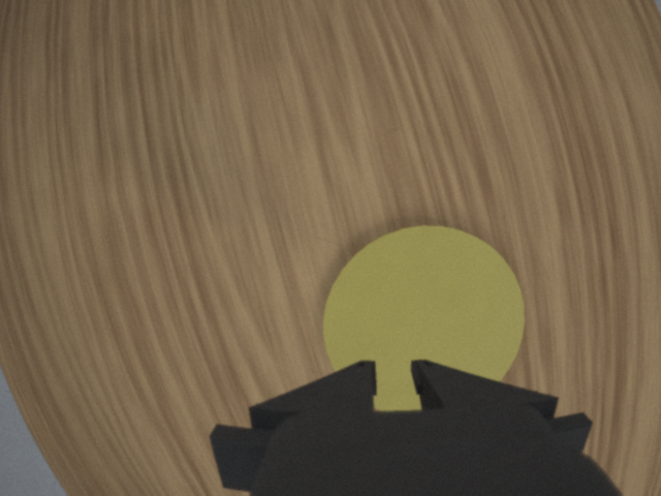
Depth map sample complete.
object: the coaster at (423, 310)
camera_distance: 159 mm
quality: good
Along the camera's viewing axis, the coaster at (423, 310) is 159 mm out.
